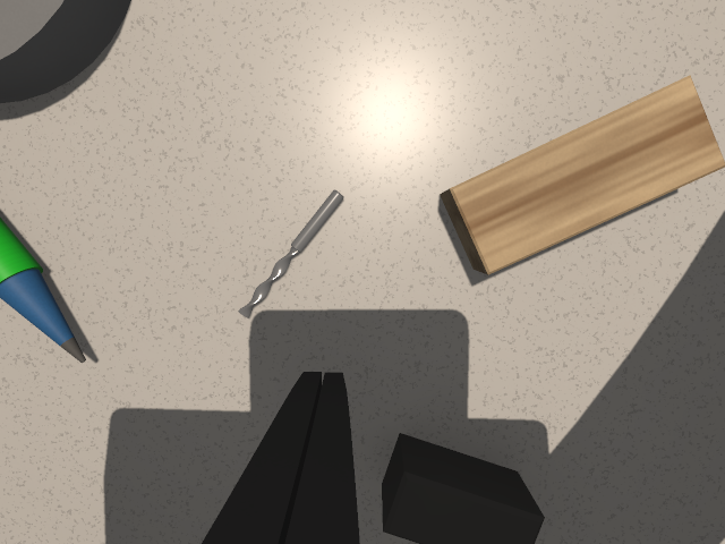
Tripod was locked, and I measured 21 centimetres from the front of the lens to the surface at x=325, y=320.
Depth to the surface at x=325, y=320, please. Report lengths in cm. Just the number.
21

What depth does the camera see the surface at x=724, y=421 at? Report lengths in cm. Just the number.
20.9

